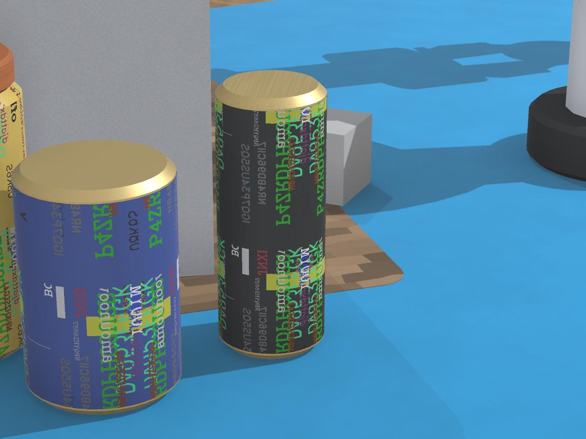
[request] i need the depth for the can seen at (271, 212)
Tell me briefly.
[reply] Close to 0.718 m.
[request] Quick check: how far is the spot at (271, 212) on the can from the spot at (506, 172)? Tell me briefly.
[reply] Straight line: 0.316 m.
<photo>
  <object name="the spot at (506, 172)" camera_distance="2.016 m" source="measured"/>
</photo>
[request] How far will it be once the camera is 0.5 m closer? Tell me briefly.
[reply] That comes to 1.516 m.
